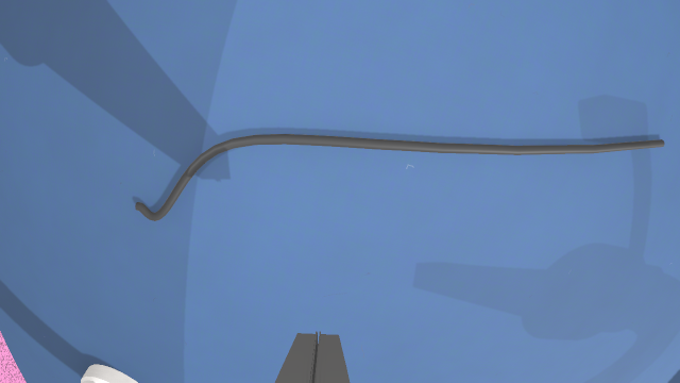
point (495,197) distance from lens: 17.8 cm
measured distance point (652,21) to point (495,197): 16.2 cm
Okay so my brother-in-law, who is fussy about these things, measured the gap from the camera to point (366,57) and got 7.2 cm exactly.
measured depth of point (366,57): 7.2 cm
